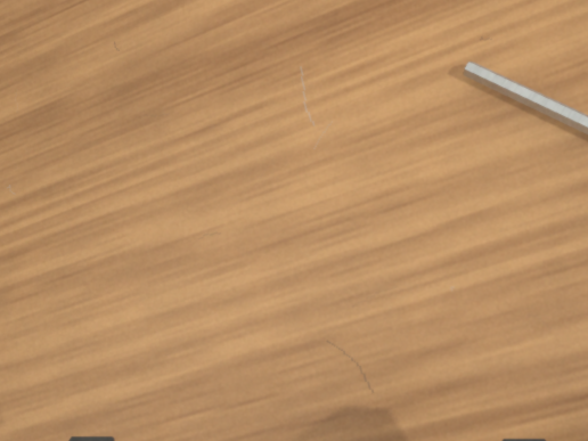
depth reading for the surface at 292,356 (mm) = 191
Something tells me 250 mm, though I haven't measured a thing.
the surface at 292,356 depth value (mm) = 191
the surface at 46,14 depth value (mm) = 251
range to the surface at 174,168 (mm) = 218
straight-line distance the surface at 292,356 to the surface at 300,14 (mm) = 102
